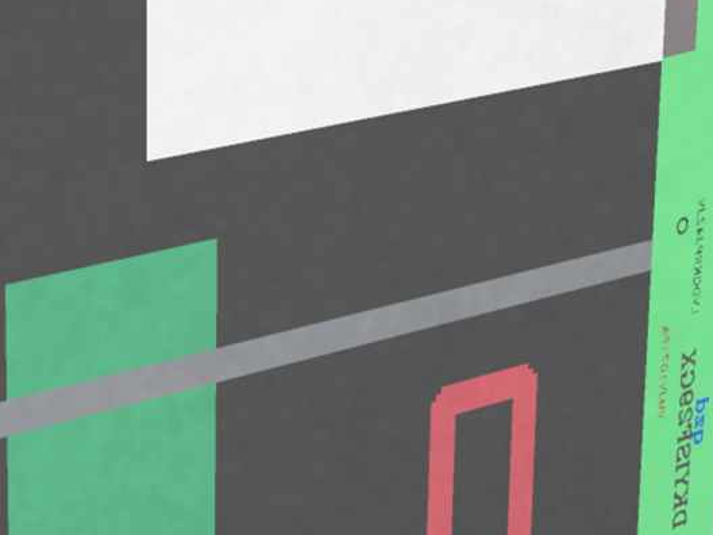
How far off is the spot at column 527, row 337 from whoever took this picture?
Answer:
Around 0.16 m.
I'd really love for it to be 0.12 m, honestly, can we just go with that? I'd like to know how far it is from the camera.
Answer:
Its depth is about 0.16 m.
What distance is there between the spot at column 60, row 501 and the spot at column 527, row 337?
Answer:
They're about 0.03 m apart.
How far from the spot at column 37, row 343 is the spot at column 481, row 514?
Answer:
Roughly 0.03 m.
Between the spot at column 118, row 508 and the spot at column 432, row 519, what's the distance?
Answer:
My estimate is 0.02 m.
